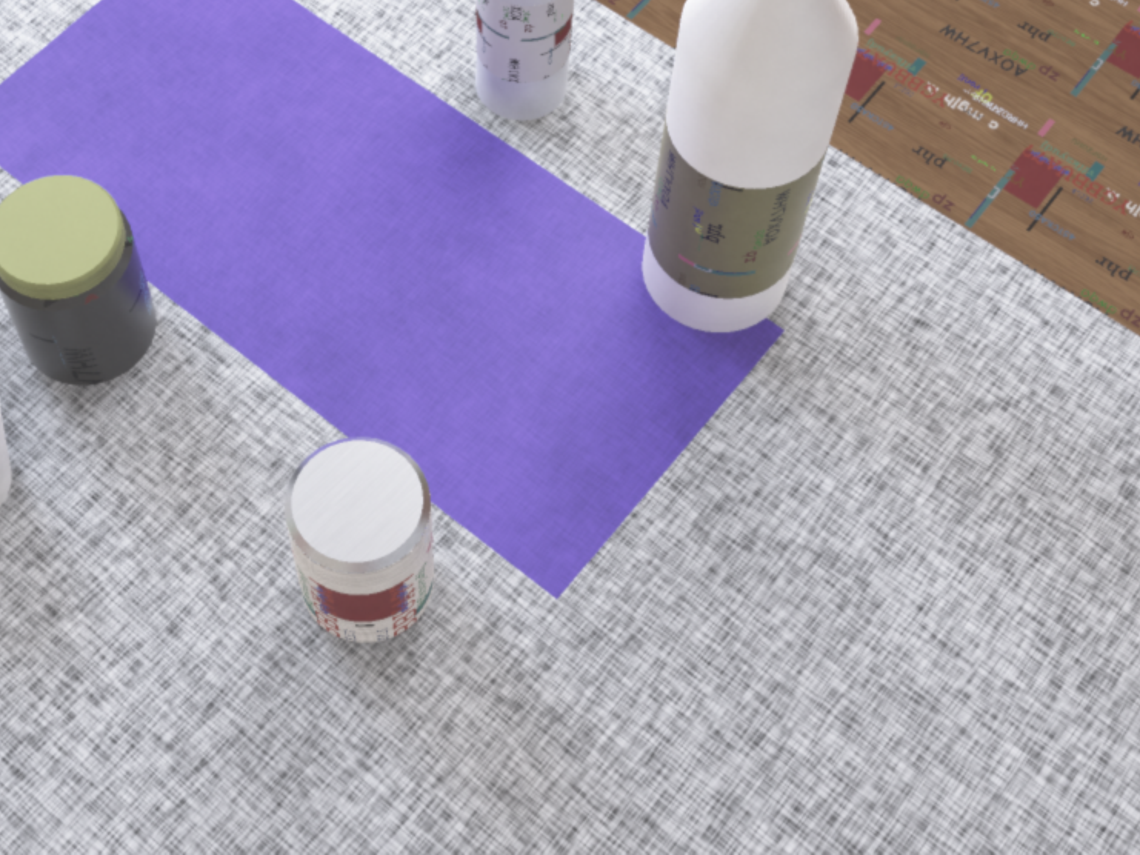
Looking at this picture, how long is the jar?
5 inches
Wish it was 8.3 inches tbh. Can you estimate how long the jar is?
5 inches
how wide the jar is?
3 inches
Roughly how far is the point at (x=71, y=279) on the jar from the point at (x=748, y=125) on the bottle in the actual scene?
14.4 inches
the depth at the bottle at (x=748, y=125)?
35 inches
